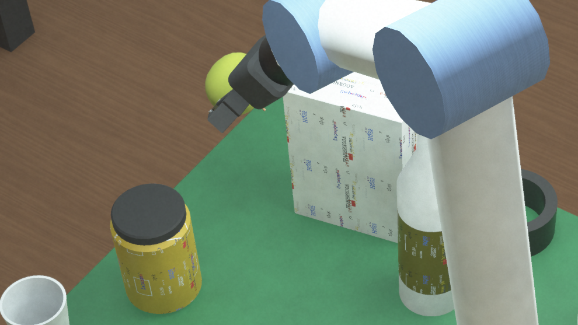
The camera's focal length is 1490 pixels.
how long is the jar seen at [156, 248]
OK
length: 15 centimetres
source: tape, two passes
15 centimetres.
